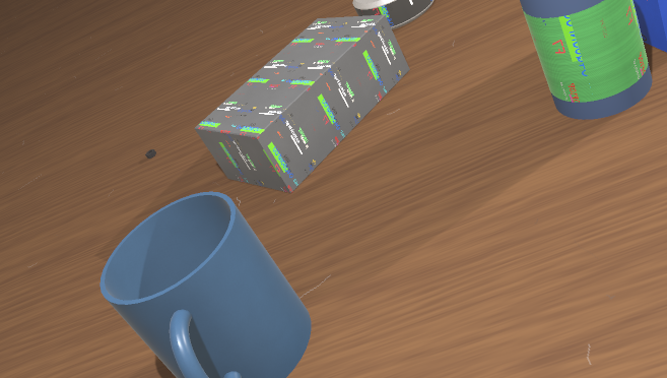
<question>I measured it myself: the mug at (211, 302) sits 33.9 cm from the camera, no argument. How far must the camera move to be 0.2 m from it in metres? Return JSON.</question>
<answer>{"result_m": 0.139}</answer>
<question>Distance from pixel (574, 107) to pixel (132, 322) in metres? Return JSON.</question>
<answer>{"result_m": 0.278}</answer>
